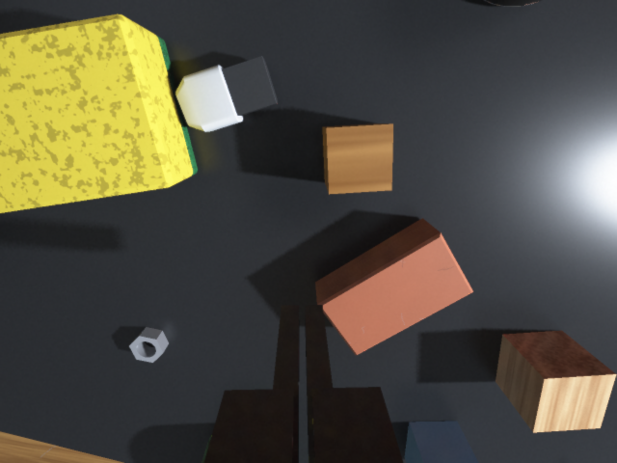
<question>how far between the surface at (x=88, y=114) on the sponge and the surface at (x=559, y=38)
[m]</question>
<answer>~0.195m</answer>
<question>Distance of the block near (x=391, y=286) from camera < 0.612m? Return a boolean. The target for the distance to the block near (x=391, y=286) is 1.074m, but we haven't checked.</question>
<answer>true</answer>
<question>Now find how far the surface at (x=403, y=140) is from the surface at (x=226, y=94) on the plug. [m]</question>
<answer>~0.083m</answer>
